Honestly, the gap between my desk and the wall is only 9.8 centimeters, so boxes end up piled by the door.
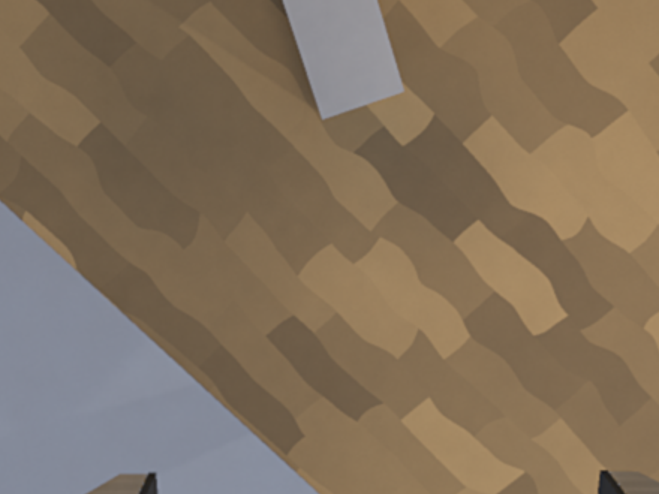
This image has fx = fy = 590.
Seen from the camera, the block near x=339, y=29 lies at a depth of 21.2 centimeters.
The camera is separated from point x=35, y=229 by 27.8 centimeters.
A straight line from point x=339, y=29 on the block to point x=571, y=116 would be 11.7 centimeters long.
